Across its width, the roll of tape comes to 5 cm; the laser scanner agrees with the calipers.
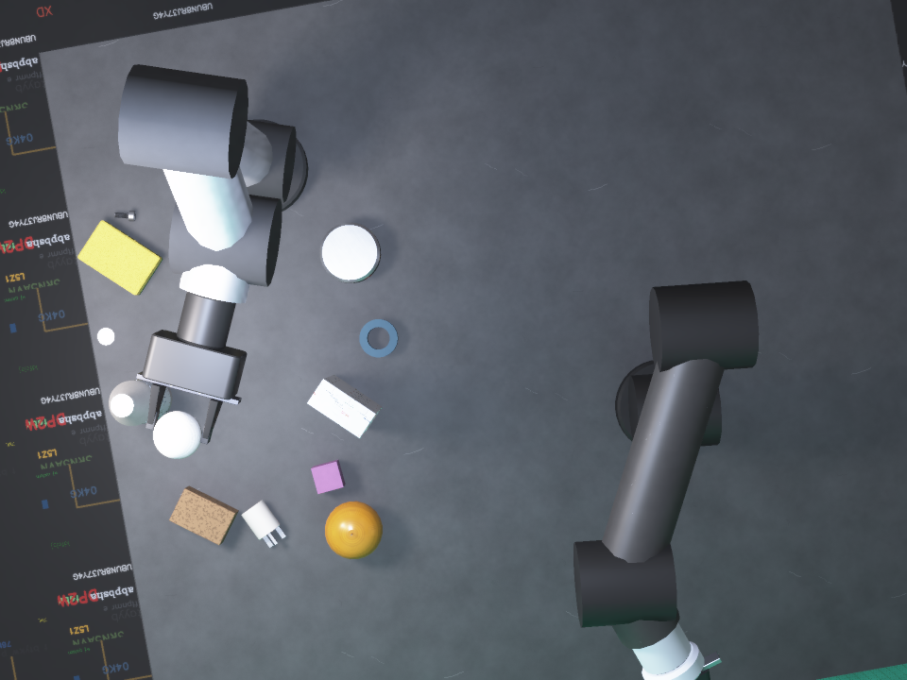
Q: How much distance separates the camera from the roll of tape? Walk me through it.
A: True size = 5.0 cm (from the question)
Edges: (359, 338), (397, 338)
Size in pixels = 397 − 359 = 38 px
Focal length ≈ 1480 px
Distance = focal length × true size ÷ size in pixels = 1480 × 5.0 ÷ 38 = 194.7 cm
